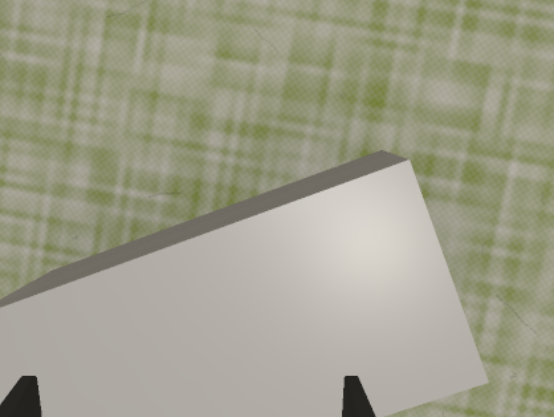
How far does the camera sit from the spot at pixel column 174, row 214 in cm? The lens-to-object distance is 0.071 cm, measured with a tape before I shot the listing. 0.071 cm can't be right. It looks like about 18.3 cm.
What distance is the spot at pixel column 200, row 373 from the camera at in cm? approx. 13.5 cm
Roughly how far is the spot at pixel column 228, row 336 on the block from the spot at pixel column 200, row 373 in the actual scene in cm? approx. 0.9 cm
